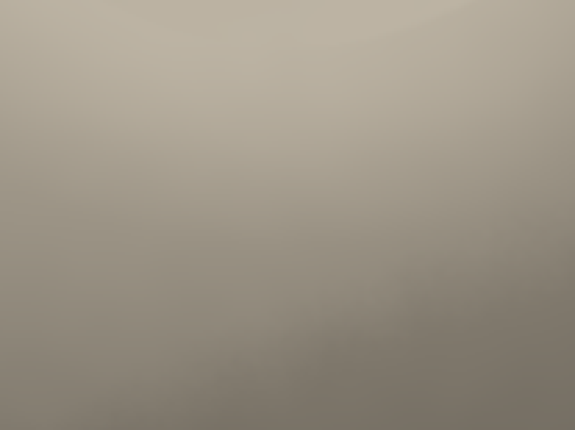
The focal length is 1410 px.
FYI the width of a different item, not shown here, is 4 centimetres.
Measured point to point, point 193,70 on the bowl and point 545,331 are 6 centimetres apart.
